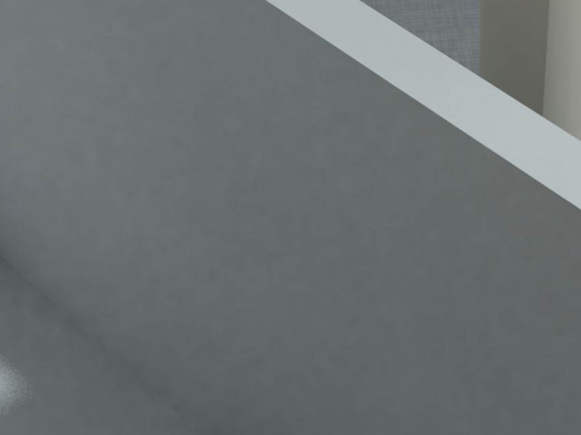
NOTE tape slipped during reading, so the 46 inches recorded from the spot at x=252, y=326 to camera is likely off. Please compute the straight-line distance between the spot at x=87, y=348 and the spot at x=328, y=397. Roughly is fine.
6 inches
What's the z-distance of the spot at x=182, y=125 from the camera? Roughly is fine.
17 inches
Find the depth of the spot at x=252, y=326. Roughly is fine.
19 inches
